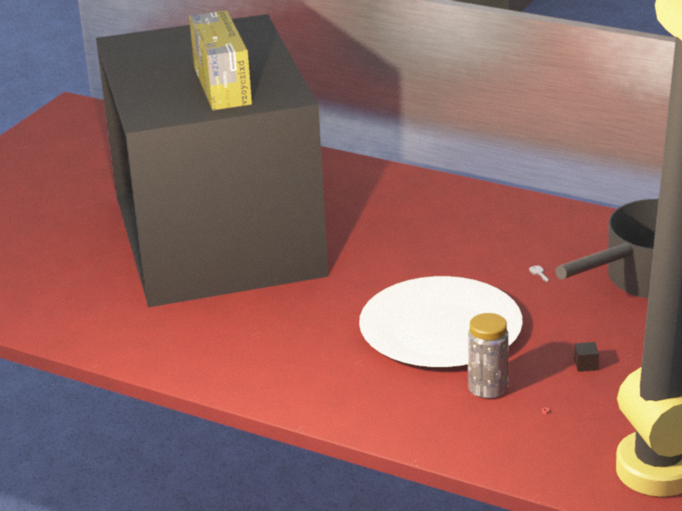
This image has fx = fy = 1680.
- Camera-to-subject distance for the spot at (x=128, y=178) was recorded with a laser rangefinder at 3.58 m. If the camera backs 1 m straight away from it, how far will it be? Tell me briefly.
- Going by the figure you gave, it's 4.58 m.
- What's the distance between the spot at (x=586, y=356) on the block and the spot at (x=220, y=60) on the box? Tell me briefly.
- It comes to 0.85 m.
